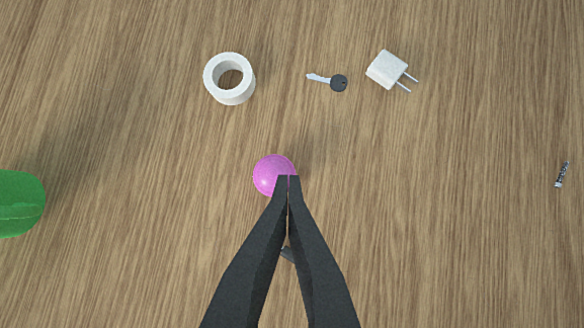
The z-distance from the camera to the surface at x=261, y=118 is 280 millimeters.
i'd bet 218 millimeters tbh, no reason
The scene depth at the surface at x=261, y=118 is 280 millimeters.
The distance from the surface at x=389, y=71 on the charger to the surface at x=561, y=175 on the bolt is 189 millimeters.
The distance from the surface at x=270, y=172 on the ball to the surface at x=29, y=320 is 273 millimeters.
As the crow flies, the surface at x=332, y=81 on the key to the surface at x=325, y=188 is 111 millimeters.
